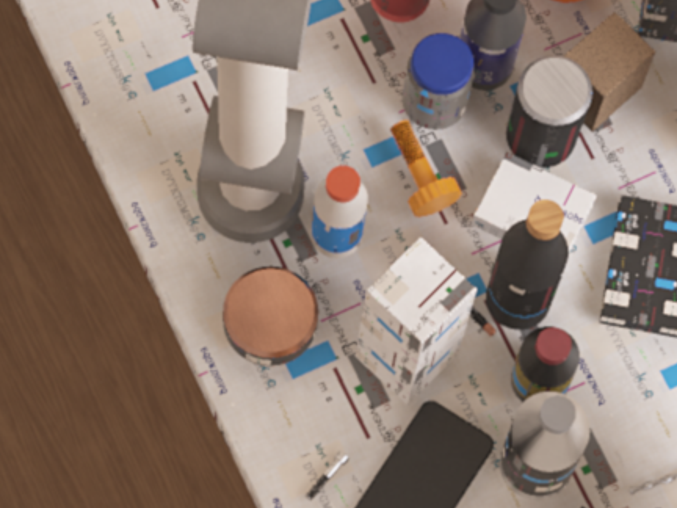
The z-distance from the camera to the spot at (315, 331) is 2.59 meters.
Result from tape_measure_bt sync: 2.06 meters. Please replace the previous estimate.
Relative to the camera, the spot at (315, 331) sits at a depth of 2.06 meters.
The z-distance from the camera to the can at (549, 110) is 2.03 meters.
